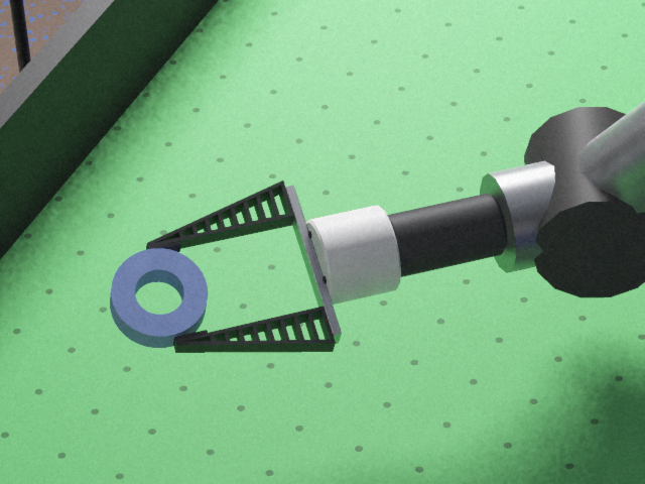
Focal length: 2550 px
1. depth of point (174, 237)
1.68 metres
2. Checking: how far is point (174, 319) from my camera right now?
1.65 metres
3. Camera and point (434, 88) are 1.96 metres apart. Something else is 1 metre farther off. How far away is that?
2.96 metres
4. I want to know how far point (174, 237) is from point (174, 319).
0.06 metres
